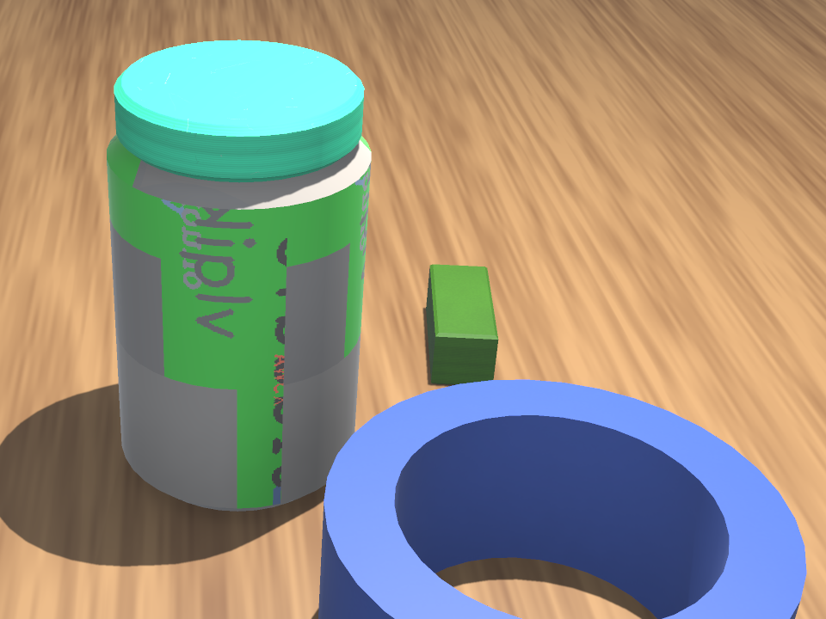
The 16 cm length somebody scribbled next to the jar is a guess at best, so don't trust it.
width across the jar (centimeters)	6.7
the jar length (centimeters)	13.1
